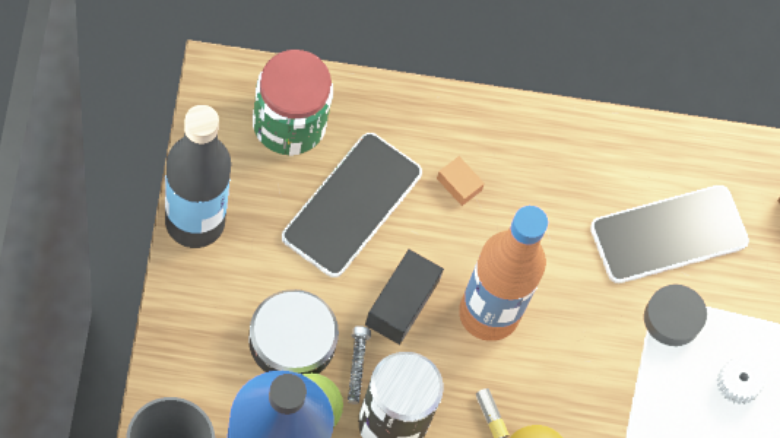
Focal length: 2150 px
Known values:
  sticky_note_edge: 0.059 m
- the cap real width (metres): 0.05
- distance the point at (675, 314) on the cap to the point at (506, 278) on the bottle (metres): 0.16
